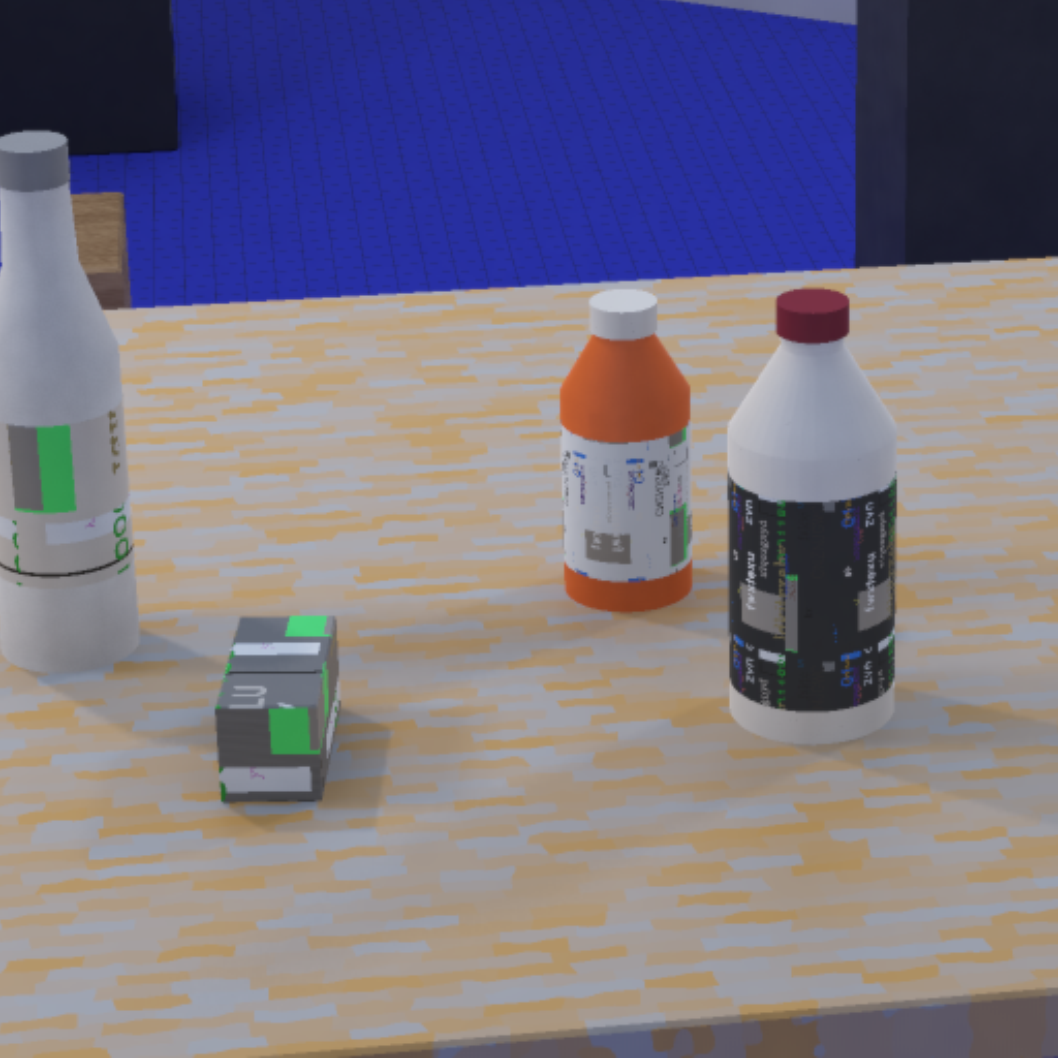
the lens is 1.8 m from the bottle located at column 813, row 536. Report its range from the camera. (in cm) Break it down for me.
Depth ≈ 180.0 cm (given)
There's nothing to calculate: the depth is 180.0 cm.
